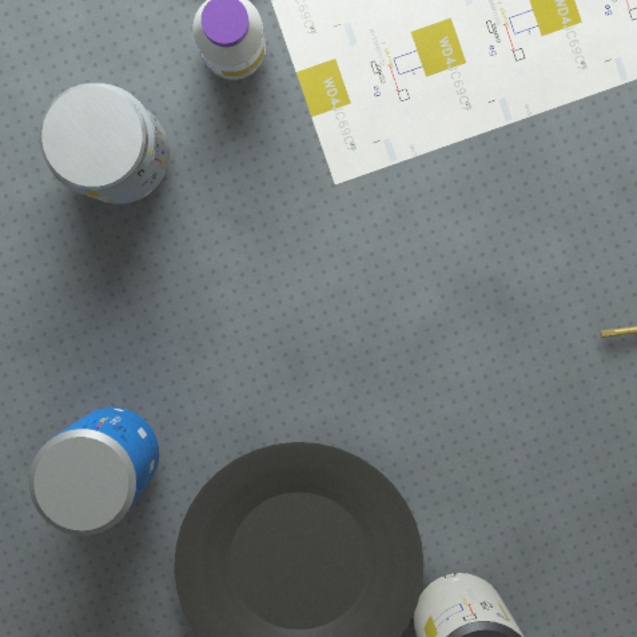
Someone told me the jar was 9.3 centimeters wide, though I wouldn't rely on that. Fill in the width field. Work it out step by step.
Depth: about 71.4 cm
Edge pixels: (87, 195), (122, 90)
Size in pixels = sqrt((122 - 87)^2 + (195 - 90)^2) = 111 px
Focal length: about 1150 px
Physical size = depth * size in pixels / focal length = 71.4 * 111 / 1150 = 6.9 cm
